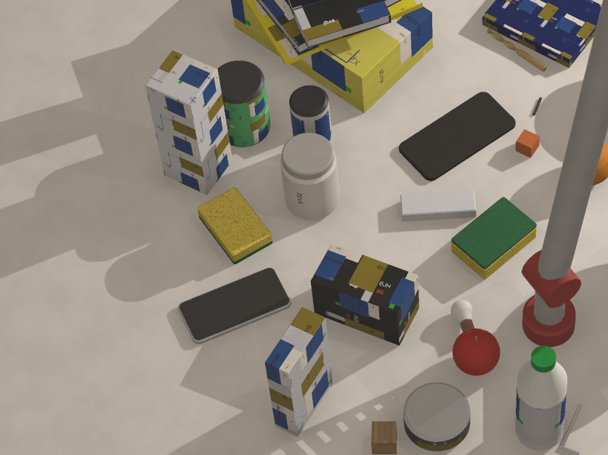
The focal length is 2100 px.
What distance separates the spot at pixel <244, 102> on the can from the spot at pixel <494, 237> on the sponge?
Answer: Somewhere around 0.4 m.
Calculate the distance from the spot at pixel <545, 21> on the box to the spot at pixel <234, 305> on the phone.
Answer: The distance is about 0.6 m.
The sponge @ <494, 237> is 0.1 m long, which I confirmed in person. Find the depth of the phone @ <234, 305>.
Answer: Depth: 2.6 m.
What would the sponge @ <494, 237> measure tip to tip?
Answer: 0.1 m.
